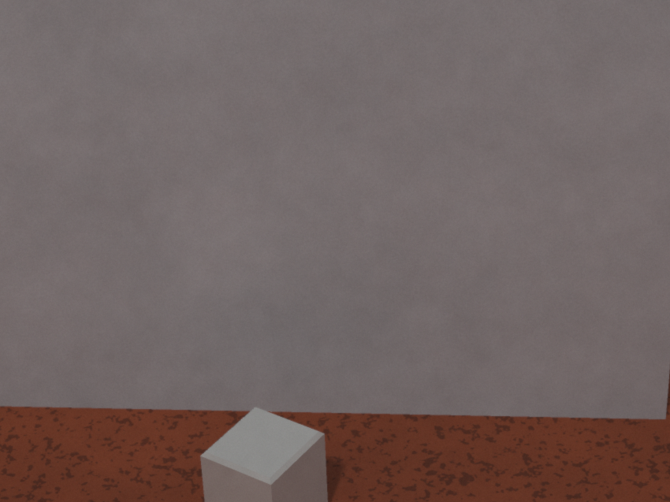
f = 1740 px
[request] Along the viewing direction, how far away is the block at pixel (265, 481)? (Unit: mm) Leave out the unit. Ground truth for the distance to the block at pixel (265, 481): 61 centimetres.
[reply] 610
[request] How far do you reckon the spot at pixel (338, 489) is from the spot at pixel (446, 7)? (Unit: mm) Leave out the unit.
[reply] 188
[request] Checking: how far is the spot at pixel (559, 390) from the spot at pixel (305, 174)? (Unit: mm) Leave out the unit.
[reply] 137
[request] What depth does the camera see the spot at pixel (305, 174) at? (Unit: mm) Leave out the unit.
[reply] 645
